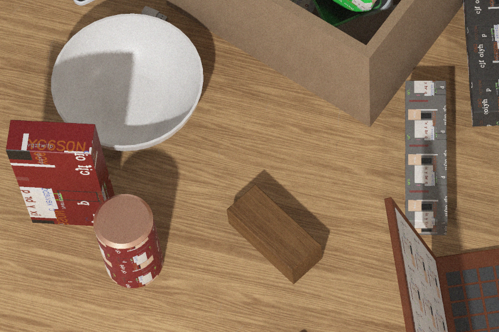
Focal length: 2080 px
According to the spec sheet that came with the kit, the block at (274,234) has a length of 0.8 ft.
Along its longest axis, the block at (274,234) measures 0.8 ft.
